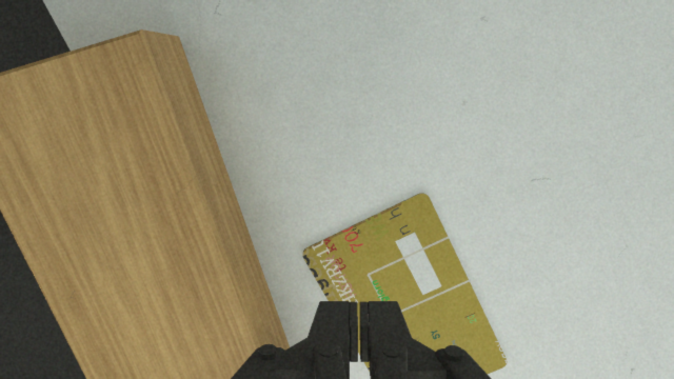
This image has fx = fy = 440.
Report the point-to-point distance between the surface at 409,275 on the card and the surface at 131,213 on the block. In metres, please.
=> Straight line: 0.103 m.
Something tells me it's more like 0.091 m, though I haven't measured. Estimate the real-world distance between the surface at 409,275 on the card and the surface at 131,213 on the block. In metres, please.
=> ~0.103 m
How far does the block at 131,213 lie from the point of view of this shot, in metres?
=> Its depth is about 0.135 m.
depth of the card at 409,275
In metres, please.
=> Depth: 0.176 m.
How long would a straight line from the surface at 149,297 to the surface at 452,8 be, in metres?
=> I'd say 0.138 m.
